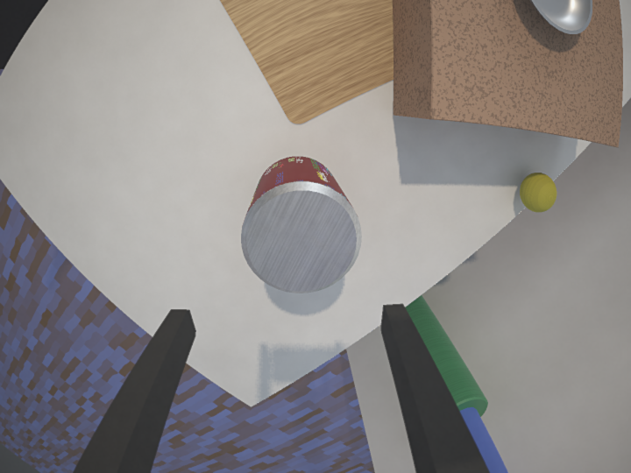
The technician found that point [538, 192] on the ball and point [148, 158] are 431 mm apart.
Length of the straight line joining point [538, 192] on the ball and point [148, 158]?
431 mm
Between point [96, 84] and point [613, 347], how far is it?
approx. 900 mm
